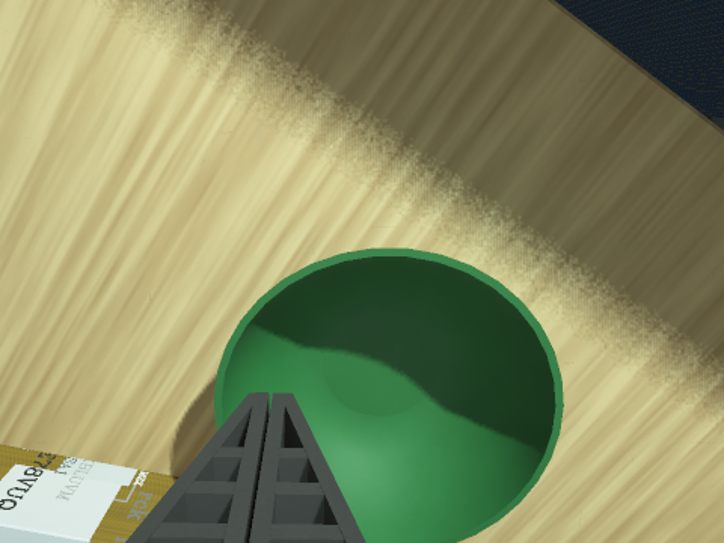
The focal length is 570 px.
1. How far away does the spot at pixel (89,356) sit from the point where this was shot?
26 cm.
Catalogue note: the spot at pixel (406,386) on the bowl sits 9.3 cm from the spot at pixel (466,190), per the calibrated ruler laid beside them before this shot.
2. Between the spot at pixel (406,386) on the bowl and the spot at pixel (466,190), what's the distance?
9.3 cm.
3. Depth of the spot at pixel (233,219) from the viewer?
24.4 cm.
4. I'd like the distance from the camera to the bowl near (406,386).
26.4 cm.
